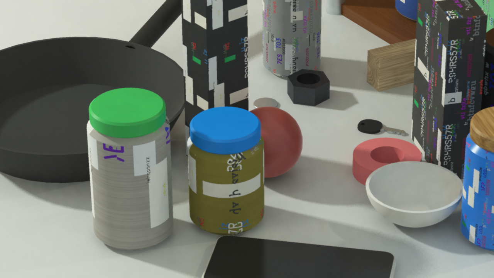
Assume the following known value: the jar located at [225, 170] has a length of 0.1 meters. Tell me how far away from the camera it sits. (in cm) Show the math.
True size = 10.0 cm (given)
Edge pixels: (225, 106), (226, 234)
Size in the image = sqrt((226 - 225)^2 + (234 - 106)^2) = 128 px
Focal length: about 1660 px
Distance = focal length * true size / size in the image = 1660 * 10.0 / 128 = 129.7 cm
